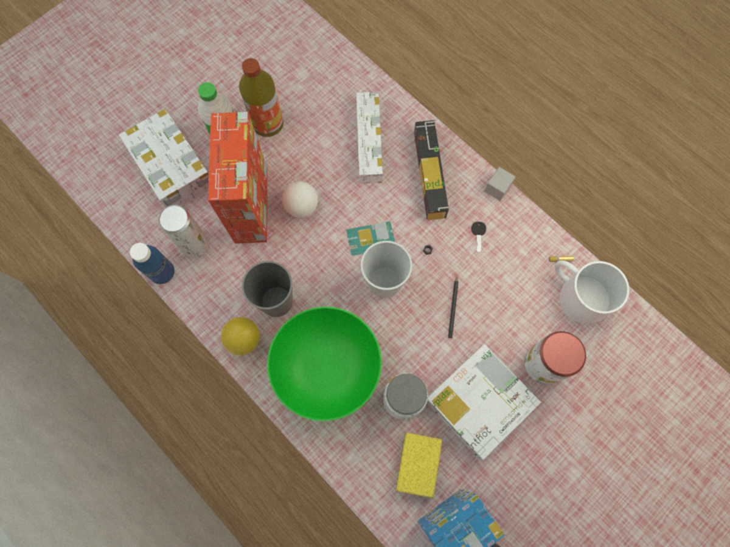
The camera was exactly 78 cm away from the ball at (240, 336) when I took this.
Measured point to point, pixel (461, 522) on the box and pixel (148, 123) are 67.1 cm apart.
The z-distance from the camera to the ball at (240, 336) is 78 cm.
